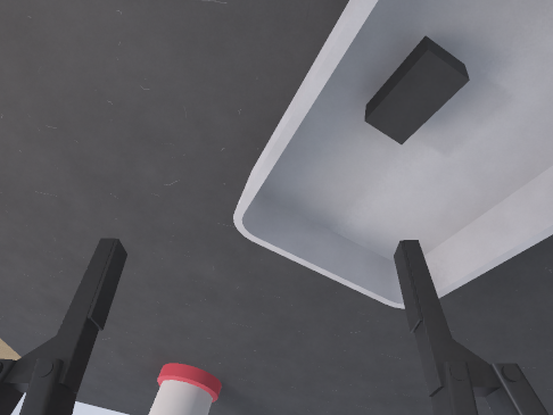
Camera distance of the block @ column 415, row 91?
Roughly 16.4 cm from the viewpoint.
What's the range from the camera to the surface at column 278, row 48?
Close to 18.3 cm.
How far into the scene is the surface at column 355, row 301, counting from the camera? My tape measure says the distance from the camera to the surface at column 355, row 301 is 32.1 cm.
That's 32.1 cm.
